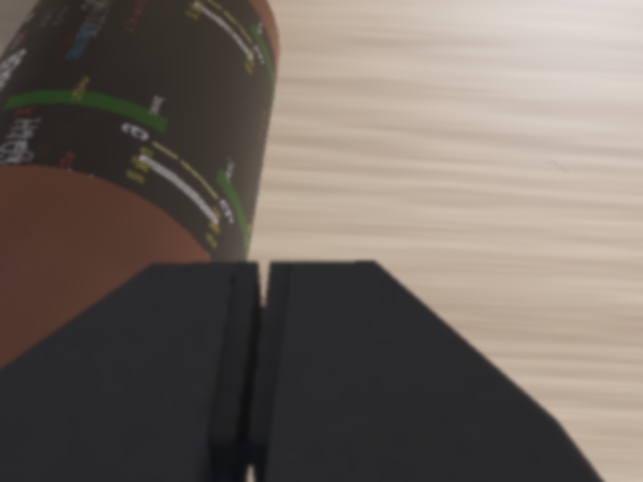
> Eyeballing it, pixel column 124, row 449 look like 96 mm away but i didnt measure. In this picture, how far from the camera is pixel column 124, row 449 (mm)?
74 mm
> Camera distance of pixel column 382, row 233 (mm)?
324 mm
